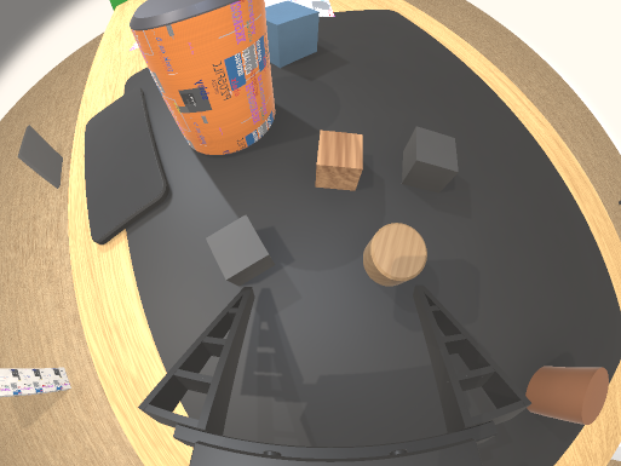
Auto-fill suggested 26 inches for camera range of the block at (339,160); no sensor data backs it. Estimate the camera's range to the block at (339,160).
5.5 inches

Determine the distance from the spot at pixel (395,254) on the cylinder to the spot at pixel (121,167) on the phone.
8.1 inches

